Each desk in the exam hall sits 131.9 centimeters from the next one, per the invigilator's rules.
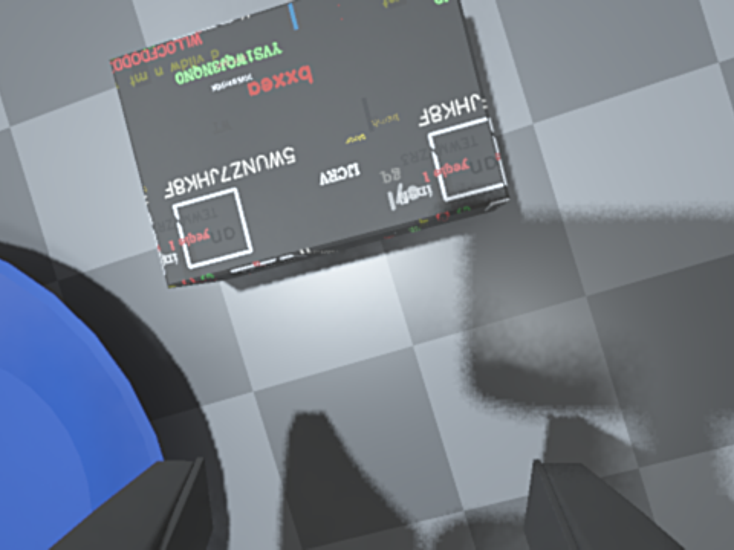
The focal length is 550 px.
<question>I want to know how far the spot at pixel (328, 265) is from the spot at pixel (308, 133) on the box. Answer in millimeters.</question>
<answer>41 millimetres</answer>
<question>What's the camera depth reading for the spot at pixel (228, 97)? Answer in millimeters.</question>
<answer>113 millimetres</answer>
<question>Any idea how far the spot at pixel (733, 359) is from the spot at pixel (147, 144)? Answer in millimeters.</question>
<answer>143 millimetres</answer>
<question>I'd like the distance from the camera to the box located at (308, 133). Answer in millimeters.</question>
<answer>111 millimetres</answer>
